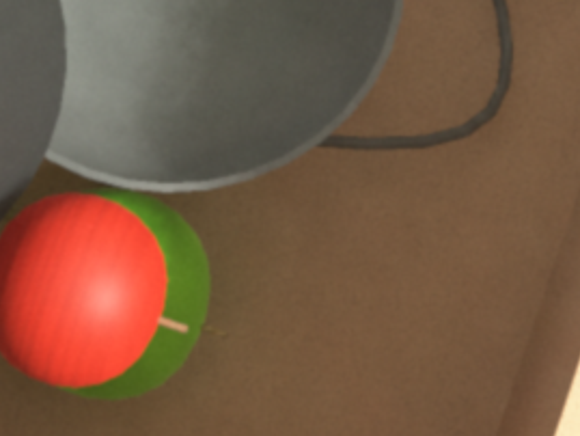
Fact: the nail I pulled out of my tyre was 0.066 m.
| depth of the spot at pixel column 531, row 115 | 0.78 m. |
